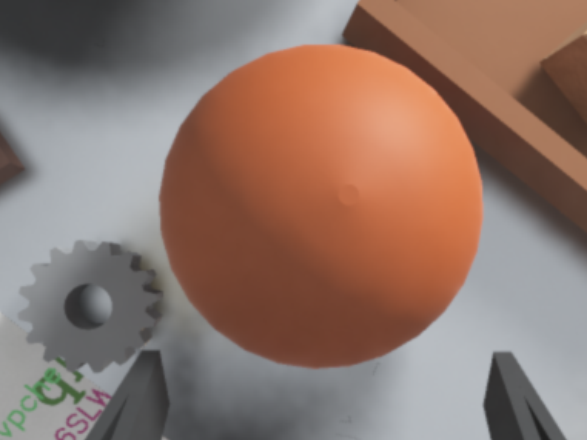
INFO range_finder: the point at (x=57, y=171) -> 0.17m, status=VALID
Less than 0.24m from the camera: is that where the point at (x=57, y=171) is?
Yes
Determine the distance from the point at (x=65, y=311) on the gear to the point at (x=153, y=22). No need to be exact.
0.08m
